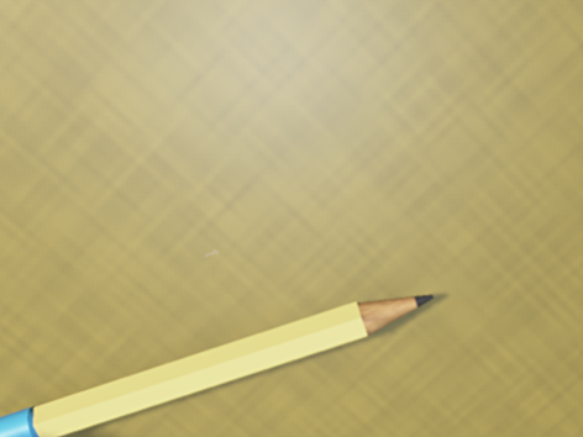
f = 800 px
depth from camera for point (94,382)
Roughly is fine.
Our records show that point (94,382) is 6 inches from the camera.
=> 6 inches
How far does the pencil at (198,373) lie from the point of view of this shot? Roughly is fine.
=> 6 inches
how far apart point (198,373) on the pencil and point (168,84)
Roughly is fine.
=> 2 inches
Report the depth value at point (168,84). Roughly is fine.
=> 5 inches
